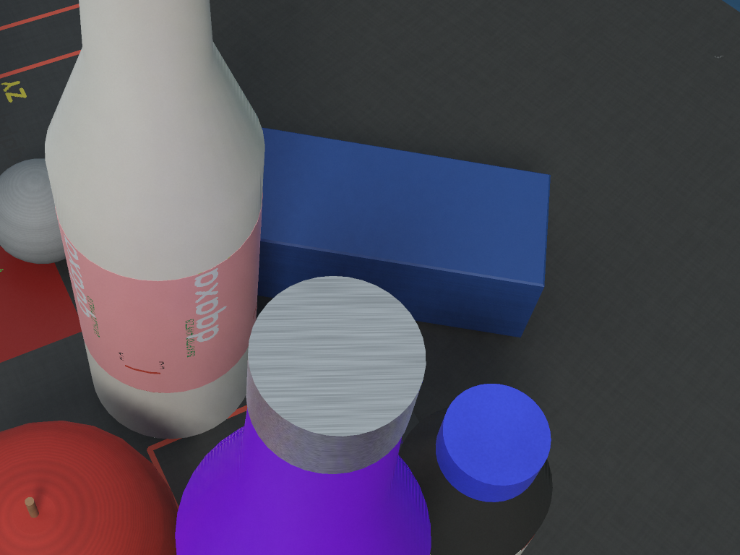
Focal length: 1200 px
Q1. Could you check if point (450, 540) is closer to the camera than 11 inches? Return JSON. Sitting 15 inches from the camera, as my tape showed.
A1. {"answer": false}

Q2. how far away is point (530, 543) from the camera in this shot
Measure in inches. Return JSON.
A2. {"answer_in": 19}

